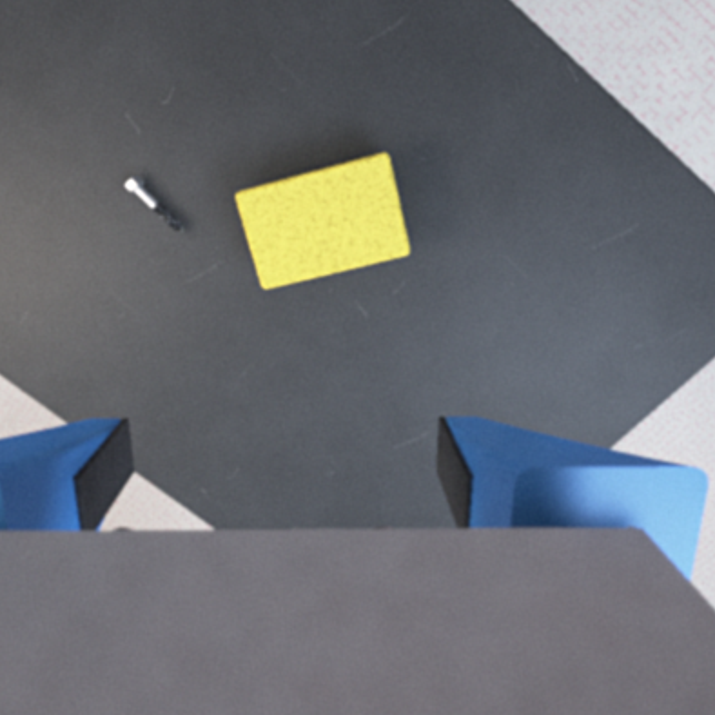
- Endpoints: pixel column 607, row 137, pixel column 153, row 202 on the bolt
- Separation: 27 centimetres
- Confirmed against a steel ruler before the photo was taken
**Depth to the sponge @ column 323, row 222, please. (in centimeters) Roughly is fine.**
About 29 centimetres.

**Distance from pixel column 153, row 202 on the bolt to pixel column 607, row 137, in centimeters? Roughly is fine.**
27 centimetres.

